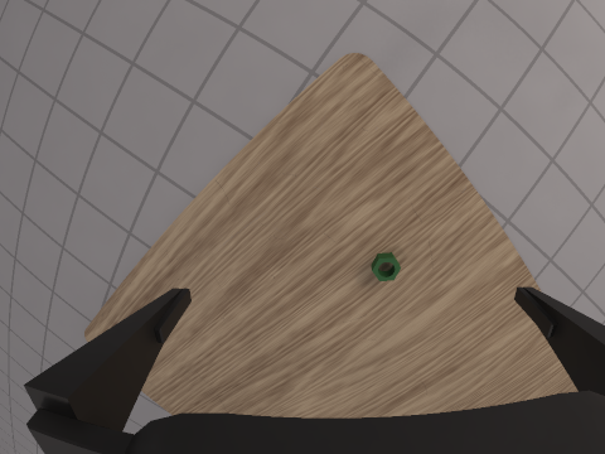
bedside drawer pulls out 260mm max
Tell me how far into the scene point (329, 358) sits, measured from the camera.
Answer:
~259mm.
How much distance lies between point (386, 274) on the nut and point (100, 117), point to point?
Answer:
~221mm.
